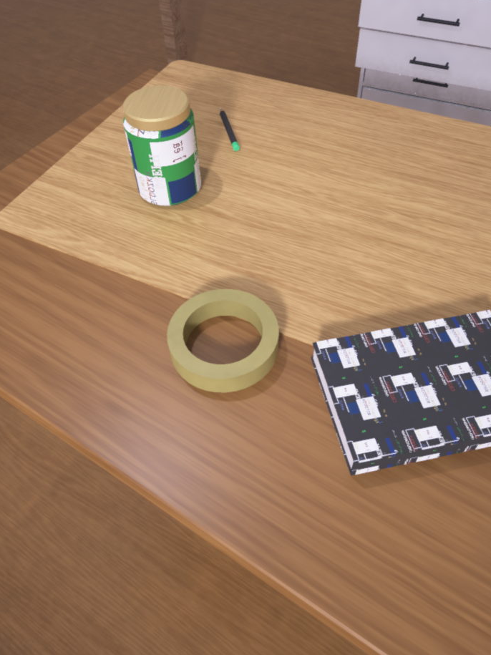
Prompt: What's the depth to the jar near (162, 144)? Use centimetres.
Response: ~59.1 centimetres

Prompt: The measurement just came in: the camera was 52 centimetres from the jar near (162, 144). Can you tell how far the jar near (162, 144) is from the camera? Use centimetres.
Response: 52 centimetres

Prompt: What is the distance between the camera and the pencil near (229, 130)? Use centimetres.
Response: ~65.7 centimetres

